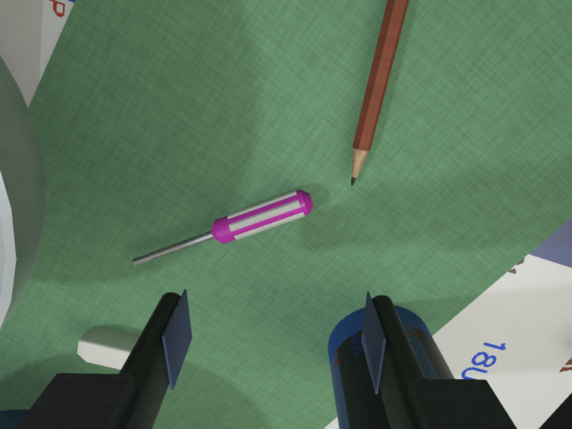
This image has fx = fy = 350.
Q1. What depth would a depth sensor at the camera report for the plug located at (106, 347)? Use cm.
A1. 18.3 cm

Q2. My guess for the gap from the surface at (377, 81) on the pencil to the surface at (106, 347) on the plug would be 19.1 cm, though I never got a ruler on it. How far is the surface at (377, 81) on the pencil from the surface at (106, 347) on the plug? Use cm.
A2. 18.5 cm

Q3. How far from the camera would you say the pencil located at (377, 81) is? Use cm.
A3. 13.6 cm

